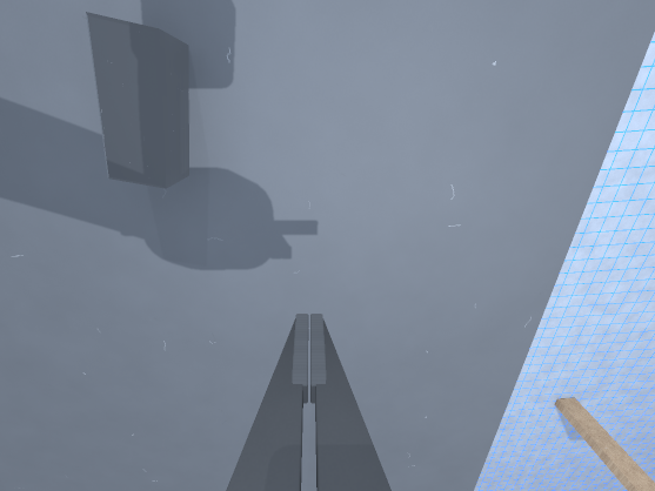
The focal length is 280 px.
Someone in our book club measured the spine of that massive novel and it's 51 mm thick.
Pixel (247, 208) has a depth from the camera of 177 mm.
